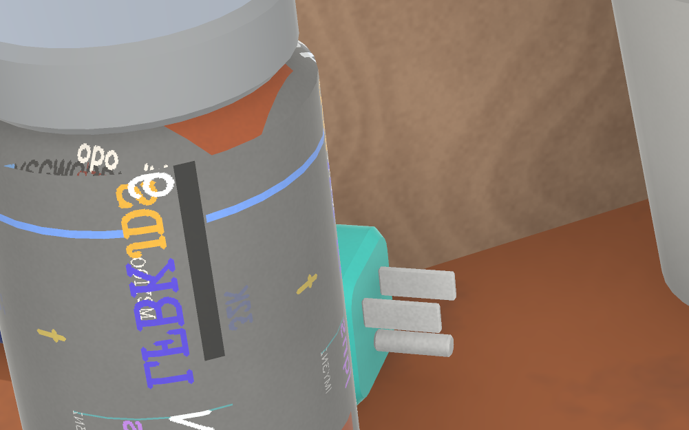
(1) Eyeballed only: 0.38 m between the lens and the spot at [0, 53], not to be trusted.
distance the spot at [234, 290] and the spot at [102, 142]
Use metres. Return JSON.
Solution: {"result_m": 0.034}
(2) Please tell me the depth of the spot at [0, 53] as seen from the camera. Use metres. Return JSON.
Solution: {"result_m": 0.29}
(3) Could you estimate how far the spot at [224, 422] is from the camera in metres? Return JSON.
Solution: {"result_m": 0.317}
